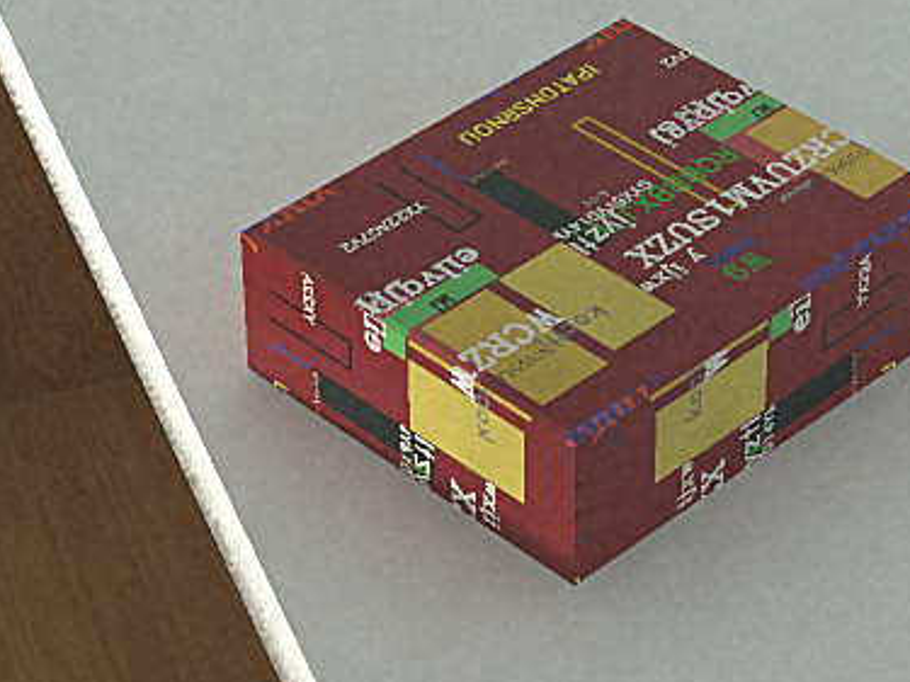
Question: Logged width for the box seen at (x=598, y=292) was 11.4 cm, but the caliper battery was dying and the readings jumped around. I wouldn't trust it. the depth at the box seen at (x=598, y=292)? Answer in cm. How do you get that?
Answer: Actual size ~ 9.0 cm
Edges: (360, 441), (823, 124)
Size in pixels = sqrt((823 - 360)**2 + (441 - 124)**2) = 561 px
Focal length ~ 3610 px
Distance = focal length * actual size / size in pixels = 3610 * 9.0 / 561 = 57.9 cm
